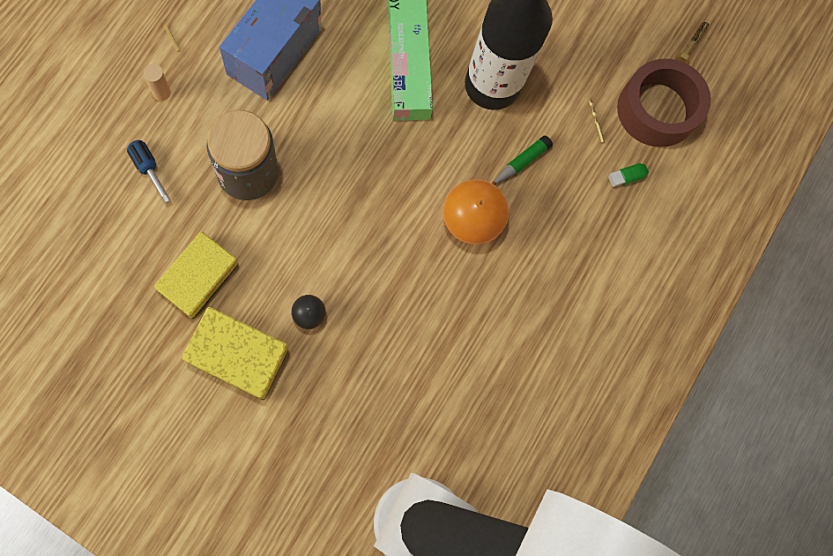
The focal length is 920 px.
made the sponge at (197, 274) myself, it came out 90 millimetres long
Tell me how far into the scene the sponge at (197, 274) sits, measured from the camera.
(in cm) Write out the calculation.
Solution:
Actual size = 9.0 cm (given)
Opposite edges: (173, 303), (220, 246)
Size in the image = √((220 − 173)² + (303 − 246)²) = 74 px
Depth = focal length × actual size ÷ size in the image = 920 × 9.0 ÷ 74 = 111.9 cm
